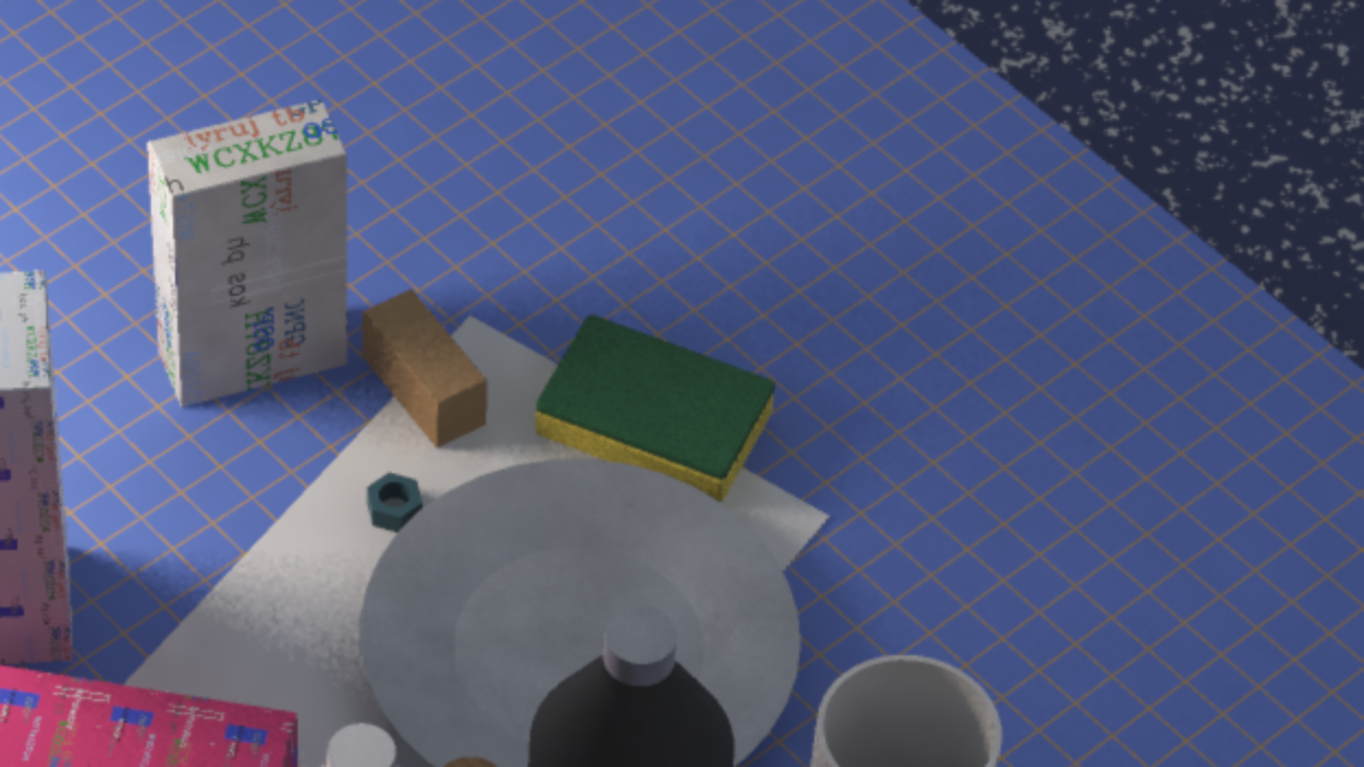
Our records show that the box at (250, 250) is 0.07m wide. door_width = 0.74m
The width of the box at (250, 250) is 0.07m.
